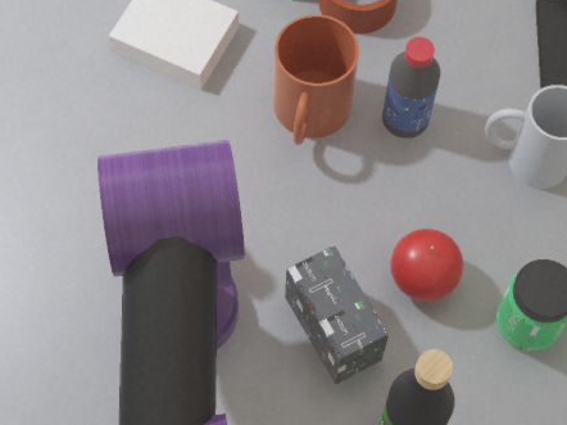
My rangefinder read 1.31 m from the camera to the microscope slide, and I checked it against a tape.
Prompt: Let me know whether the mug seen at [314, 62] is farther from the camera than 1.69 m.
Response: nope

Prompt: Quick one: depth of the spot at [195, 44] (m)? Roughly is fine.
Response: 1.41 m

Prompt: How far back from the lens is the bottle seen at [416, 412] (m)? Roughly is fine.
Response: 1.1 m

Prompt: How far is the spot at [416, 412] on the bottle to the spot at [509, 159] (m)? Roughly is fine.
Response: 0.4 m

